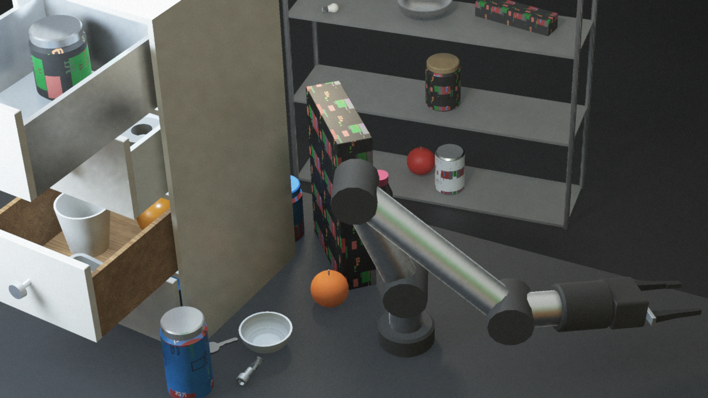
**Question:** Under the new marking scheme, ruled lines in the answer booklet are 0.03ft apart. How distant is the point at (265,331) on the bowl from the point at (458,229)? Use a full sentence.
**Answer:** A string stretched from the point at (265,331) on the bowl to the point at (458,229) would measure 4.6ft.

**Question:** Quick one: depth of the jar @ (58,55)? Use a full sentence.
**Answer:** The jar @ (58,55) has a depth from the camera of 6.6ft.

